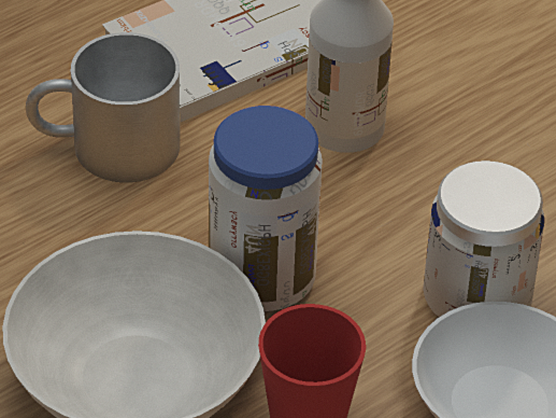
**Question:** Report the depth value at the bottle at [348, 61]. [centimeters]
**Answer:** 165

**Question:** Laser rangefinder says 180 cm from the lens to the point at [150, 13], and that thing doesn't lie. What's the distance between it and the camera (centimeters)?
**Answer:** 180

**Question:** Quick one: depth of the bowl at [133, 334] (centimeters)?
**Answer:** 157

